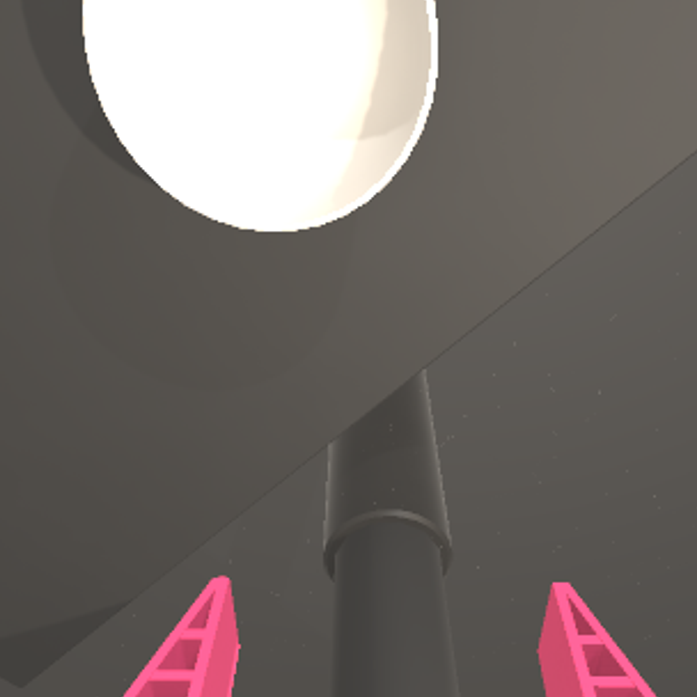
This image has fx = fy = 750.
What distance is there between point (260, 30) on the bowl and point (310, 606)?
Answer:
144.2 cm.
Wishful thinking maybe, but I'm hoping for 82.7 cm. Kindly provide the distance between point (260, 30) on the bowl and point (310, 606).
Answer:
144.2 cm.
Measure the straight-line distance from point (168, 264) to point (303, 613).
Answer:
136.3 cm.
